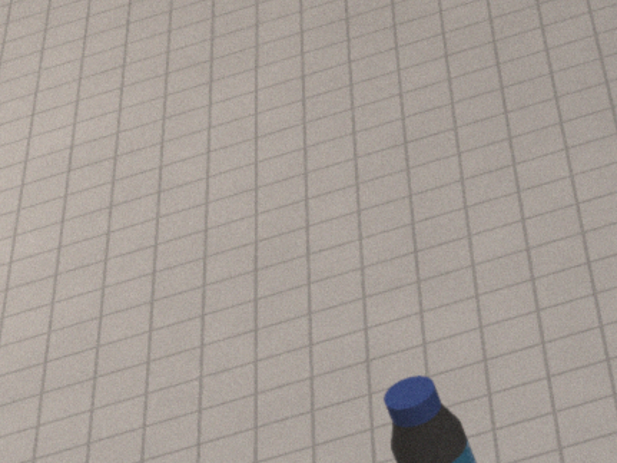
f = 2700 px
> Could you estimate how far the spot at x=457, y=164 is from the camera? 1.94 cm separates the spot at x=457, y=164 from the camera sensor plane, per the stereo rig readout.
I think there's been a mix-up: it looks like 1.94 m, not 1.94 cm.
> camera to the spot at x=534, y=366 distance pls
1.69 m
